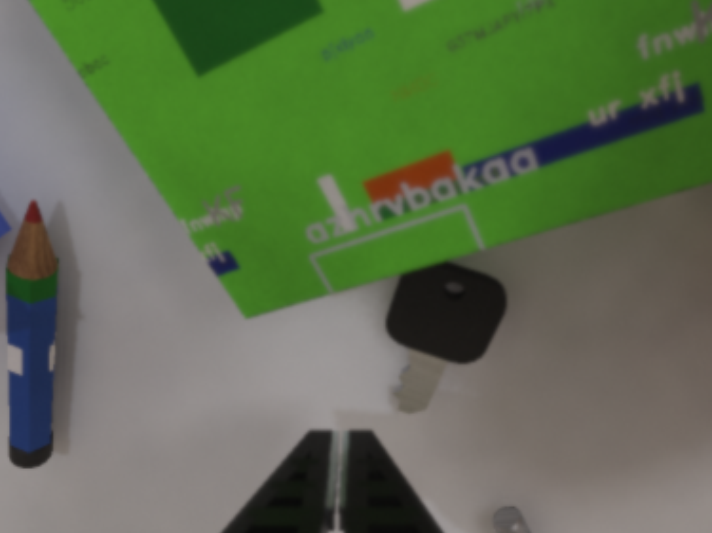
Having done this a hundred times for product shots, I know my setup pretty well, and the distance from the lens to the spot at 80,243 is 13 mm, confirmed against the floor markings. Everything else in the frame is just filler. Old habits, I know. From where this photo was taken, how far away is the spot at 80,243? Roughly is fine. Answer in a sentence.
13 mm can't be right. It looks like about 13cm.
